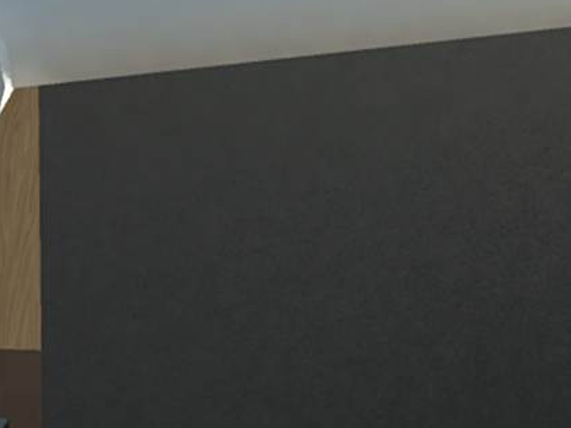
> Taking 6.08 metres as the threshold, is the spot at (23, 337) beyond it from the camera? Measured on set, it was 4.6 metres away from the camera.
No.
